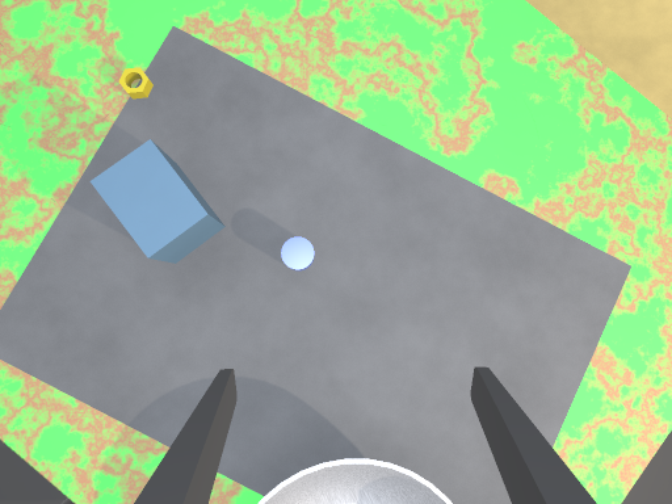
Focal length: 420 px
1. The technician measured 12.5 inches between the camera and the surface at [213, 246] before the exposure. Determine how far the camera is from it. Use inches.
12.5 inches.
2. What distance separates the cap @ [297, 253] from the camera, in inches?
11.7 inches.
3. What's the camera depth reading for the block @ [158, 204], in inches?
10.5 inches.
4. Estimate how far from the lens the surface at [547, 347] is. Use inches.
12.8 inches.
